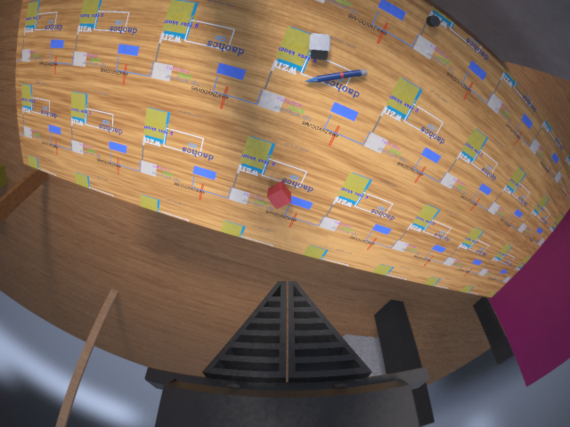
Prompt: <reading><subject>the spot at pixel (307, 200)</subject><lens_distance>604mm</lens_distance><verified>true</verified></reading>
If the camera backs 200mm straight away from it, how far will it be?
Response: 804mm.

